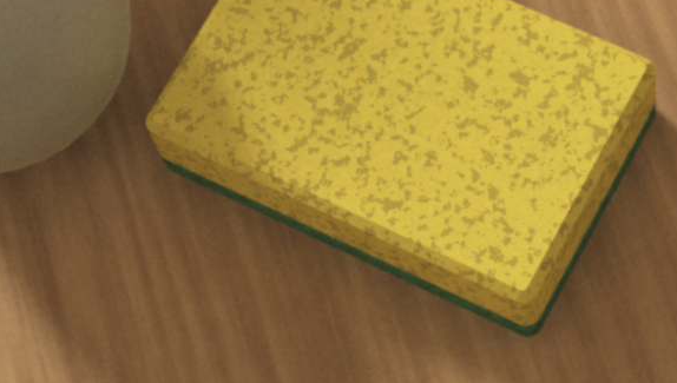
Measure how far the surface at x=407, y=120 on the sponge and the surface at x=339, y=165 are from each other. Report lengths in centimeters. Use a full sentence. The segment joining the surface at x=407, y=120 on the sponge and the surface at x=339, y=165 has a length of 1.8 cm.
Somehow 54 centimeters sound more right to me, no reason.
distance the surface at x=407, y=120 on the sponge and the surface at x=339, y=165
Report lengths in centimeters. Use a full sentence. The direct distance between the surface at x=407, y=120 on the sponge and the surface at x=339, y=165 works out to 1.8 cm.
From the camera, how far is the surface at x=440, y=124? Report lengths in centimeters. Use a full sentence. Relative to the camera, the surface at x=440, y=124 sits at a depth of 48.2 cm.
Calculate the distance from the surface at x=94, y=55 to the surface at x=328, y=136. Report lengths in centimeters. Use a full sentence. In the real scene, the surface at x=94, y=55 and the surface at x=328, y=136 are separated by 5.2 cm, point to point.
